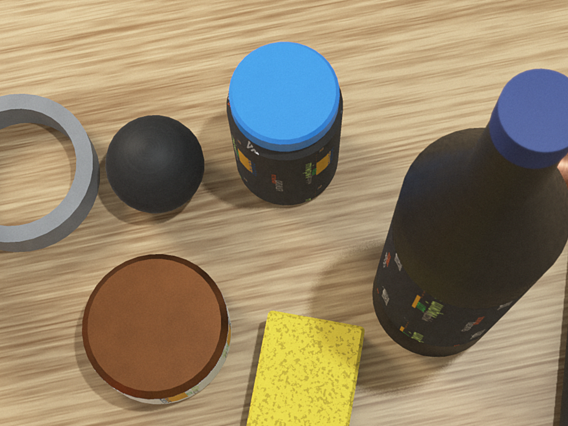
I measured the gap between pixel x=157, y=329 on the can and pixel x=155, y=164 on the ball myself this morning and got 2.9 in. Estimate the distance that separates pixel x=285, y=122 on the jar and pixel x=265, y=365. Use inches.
approx. 4.4 in
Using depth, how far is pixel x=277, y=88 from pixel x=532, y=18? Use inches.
approx. 6.8 in
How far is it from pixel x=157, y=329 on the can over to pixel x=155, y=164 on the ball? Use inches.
2.9 in
